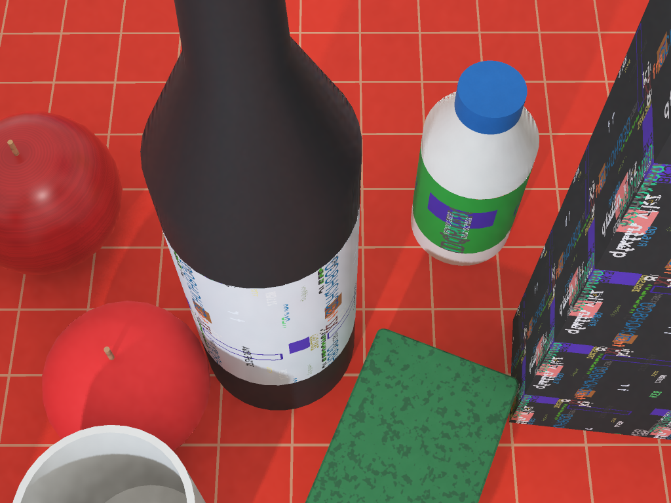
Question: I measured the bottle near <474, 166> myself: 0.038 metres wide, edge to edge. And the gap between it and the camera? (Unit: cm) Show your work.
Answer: Physical span: about 3.8 cm (given)
Edges: (420, 145), (527, 179)
Span in the image = sqrt((527 - 420)^2 + (179 - 145)^2) = 112 px
Focal length: about 980 px
Depth = focal length * physical span / span in the image = 980 * 3.8 / 112 = 33.2 cm
